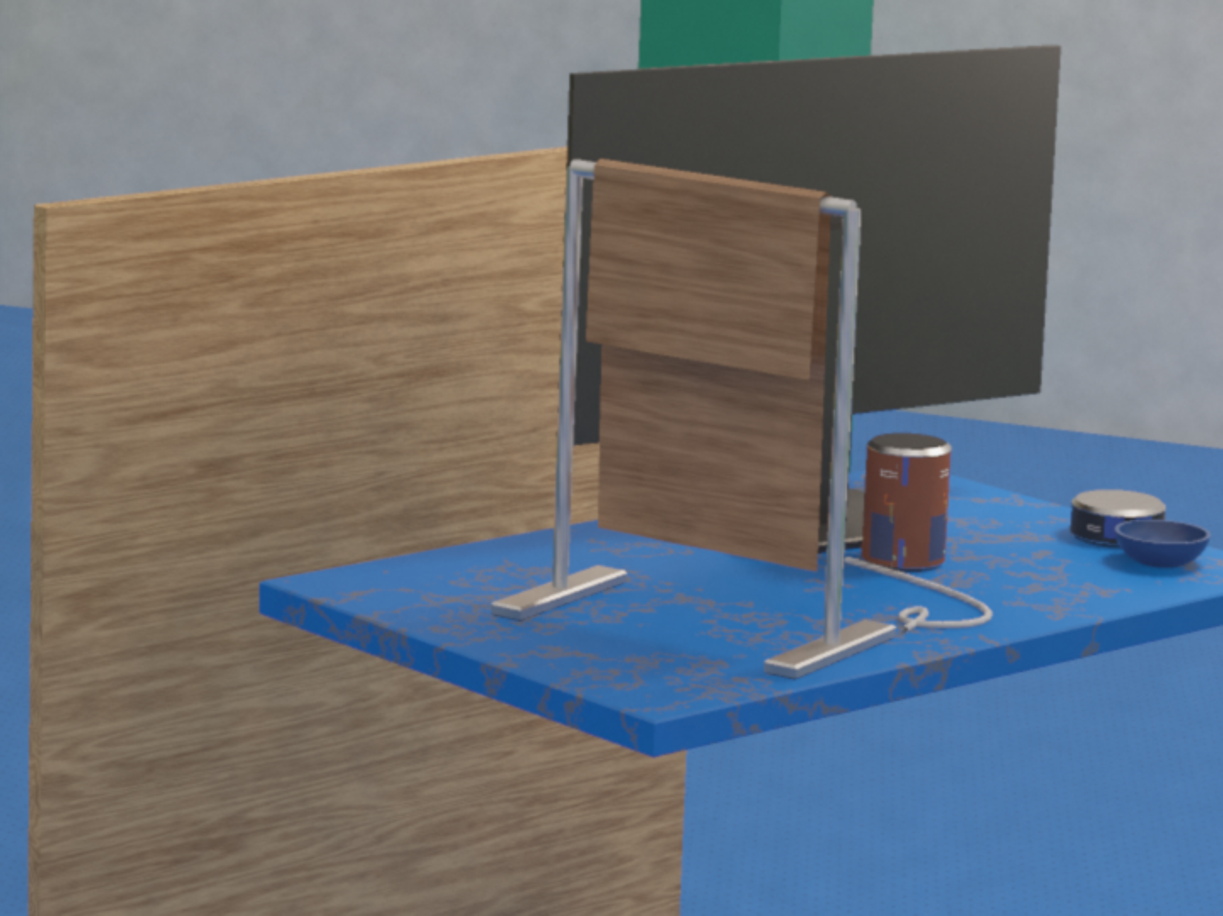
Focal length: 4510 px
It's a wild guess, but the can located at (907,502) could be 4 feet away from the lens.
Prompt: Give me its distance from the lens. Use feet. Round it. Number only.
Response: 13

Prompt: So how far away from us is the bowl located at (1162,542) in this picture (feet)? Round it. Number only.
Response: 13

